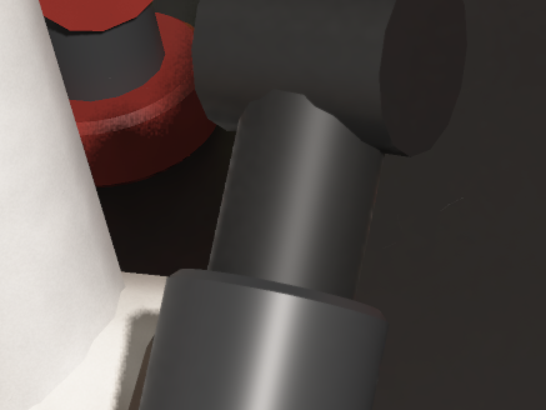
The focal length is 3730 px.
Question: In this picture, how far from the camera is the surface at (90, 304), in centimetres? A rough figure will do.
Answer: About 115cm

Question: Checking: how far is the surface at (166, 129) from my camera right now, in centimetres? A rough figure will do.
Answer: About 160cm

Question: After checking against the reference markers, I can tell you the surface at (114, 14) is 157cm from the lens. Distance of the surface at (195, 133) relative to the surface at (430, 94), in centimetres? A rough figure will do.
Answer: About 58cm

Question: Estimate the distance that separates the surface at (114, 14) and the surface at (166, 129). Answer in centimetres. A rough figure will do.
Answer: About 6cm

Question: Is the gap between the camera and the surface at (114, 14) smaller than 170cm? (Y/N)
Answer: Y

